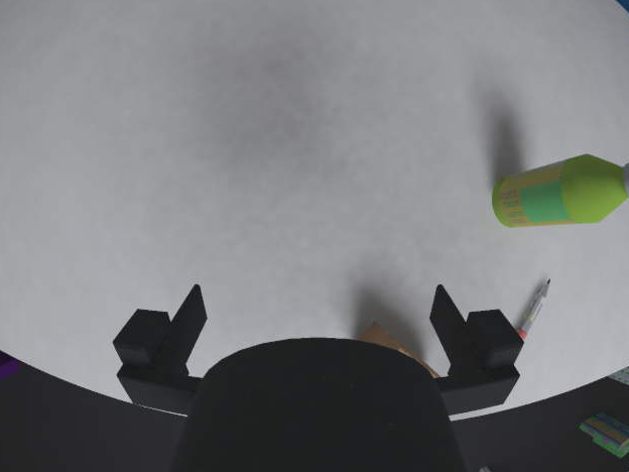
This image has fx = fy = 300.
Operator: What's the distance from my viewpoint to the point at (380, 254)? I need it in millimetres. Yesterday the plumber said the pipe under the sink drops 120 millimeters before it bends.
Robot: 299 millimeters
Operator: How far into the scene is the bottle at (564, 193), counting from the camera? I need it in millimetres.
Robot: 195 millimeters
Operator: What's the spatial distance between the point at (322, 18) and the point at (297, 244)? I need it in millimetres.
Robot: 275 millimeters
